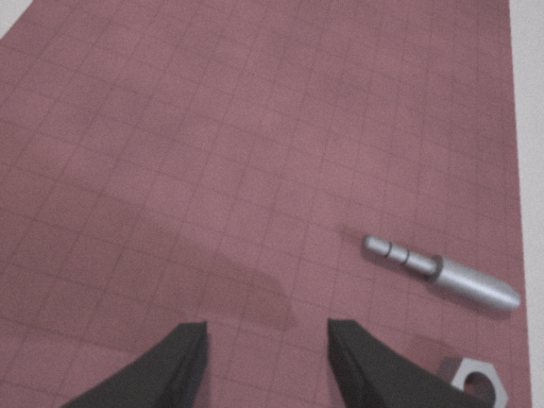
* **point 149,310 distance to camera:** 11 centimetres.
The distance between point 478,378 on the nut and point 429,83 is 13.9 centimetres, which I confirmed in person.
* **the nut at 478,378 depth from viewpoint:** 12.2 centimetres.
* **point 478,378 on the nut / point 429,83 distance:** 13.9 centimetres.
